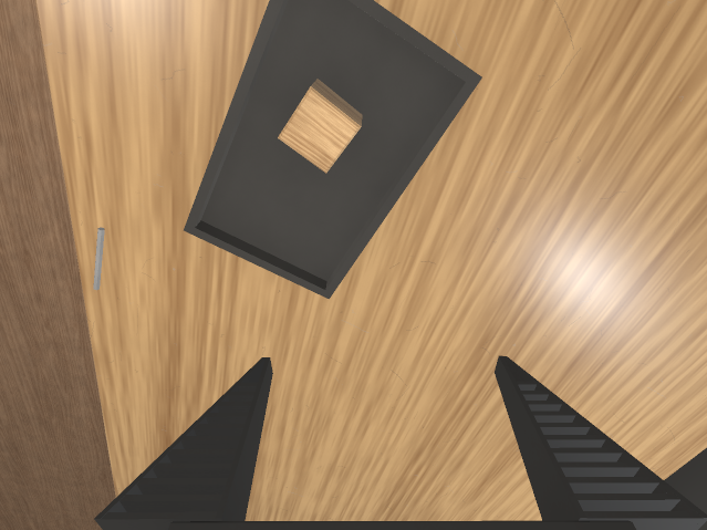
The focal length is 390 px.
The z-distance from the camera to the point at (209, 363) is 15.1 inches.
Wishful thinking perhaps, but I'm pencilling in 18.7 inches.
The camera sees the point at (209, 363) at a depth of 15.1 inches.
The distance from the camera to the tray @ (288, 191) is 11 inches.
